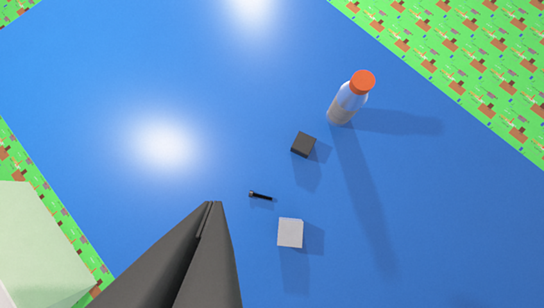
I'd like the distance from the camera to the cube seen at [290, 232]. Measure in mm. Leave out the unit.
321
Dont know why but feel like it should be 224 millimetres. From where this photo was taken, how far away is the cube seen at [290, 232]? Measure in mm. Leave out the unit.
321
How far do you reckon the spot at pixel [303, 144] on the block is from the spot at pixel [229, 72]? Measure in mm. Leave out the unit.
218
